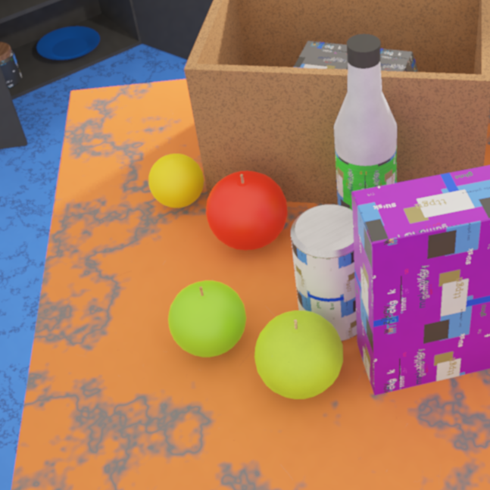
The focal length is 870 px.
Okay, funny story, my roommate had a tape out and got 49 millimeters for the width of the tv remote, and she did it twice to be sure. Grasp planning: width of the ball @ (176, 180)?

57 millimeters

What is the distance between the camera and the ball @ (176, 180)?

919 millimeters

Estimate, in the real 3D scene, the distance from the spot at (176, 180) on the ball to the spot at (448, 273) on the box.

362 millimeters

